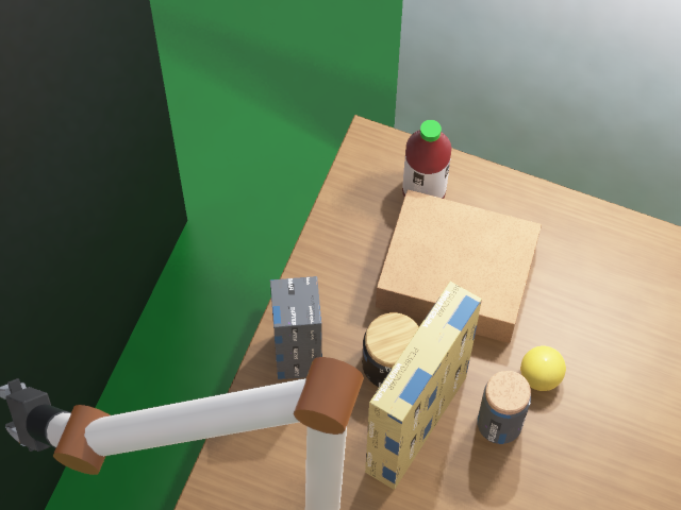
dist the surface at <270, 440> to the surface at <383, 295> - 0.27 meters
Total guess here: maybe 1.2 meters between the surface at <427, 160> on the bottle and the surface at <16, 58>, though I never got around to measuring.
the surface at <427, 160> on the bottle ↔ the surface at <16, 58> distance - 0.63 meters
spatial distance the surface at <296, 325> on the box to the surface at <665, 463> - 0.59 meters
